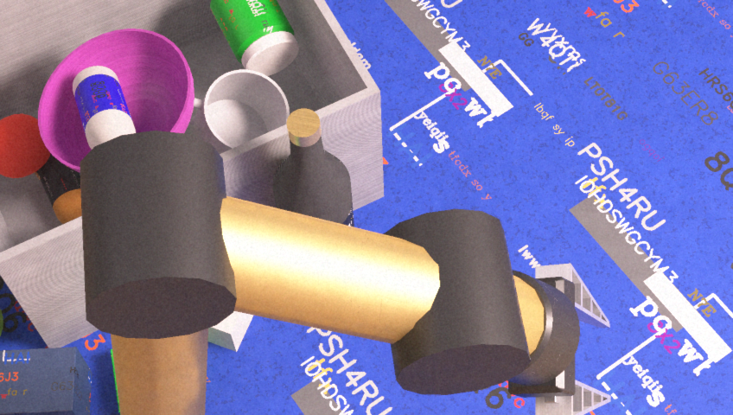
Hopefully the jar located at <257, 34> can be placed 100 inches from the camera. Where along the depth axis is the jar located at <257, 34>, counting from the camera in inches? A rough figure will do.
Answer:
54 inches.
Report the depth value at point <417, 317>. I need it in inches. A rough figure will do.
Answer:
31 inches.
